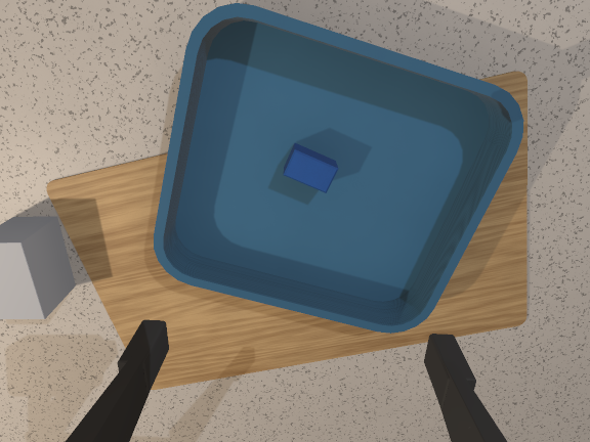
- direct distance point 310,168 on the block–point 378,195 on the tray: 63 mm.
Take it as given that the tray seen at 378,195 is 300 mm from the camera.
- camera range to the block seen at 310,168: 268 mm.
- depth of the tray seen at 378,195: 300 mm.
